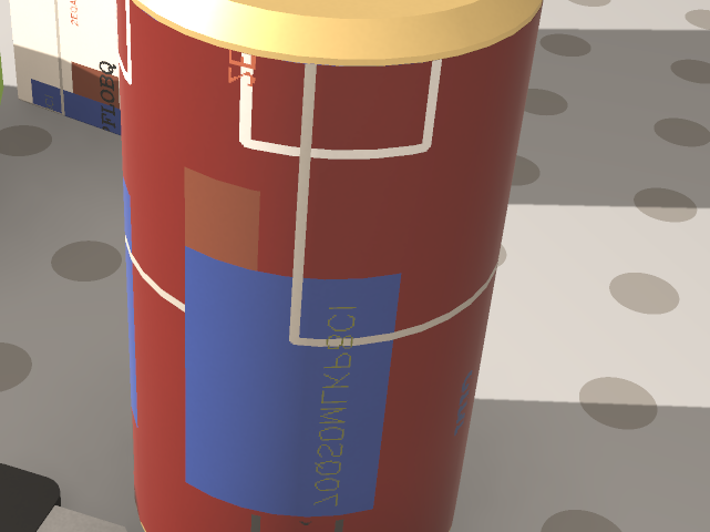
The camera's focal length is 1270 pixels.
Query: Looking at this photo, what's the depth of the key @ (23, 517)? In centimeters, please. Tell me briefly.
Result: Roughly 25 cm.
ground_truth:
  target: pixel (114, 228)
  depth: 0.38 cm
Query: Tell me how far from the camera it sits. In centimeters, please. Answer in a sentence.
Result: Roughly 33.8 cm. The 0.38 cm figure must have the wrong number or unit.
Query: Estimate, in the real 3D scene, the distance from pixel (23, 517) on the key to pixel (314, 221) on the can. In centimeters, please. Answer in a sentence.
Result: It comes to 10.5 cm.
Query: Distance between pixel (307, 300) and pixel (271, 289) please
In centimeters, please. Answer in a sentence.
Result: It's about 0.6 cm.
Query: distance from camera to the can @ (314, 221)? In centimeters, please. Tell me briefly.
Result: Roughly 18.4 cm from the viewpoint.
